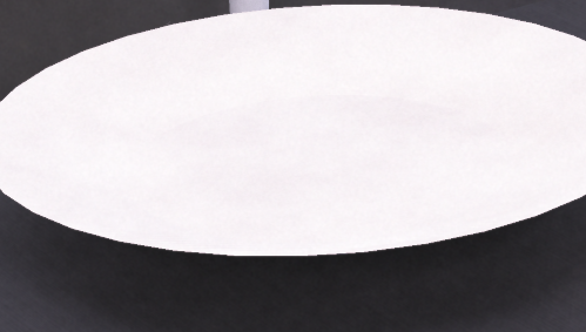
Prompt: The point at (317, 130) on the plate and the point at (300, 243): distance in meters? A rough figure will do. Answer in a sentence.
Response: The segment joining the point at (317, 130) on the plate and the point at (300, 243) has a length of 0.1 m.

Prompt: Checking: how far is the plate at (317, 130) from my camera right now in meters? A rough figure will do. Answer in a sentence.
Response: Seen from the camera, the plate at (317, 130) lies at a depth of 1.5 m.

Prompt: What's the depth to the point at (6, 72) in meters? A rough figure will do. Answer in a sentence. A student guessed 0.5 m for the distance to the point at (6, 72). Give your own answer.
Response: The distance between the lens and the point at (6, 72) is 2.6 m.

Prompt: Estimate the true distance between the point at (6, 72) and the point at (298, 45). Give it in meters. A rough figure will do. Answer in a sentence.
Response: The Euclidean distance from the point at (6, 72) to the point at (298, 45) measures 1.1 m.

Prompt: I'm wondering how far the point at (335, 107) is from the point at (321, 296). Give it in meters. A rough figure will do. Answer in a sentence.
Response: As the crow flies, the point at (321, 296) to the point at (335, 107) is 0.2 m.

